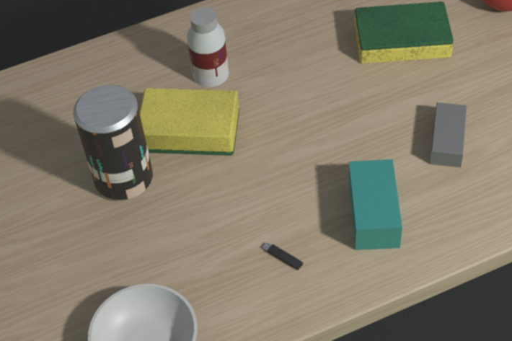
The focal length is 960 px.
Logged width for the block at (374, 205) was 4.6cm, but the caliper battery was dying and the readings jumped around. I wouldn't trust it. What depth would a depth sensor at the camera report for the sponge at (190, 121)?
The distance from the camera to the sponge at (190, 121) is 107.1cm.
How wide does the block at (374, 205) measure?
The width of the block at (374, 205) is 4.8cm.
